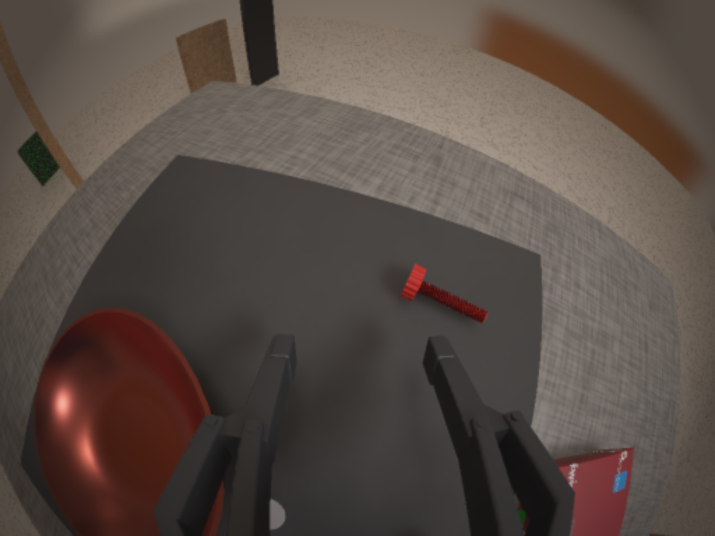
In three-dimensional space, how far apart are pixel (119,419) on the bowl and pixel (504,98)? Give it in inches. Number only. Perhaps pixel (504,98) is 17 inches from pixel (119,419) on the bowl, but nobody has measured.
113.6
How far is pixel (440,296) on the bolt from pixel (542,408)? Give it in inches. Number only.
4.6
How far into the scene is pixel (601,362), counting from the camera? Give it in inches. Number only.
6.7
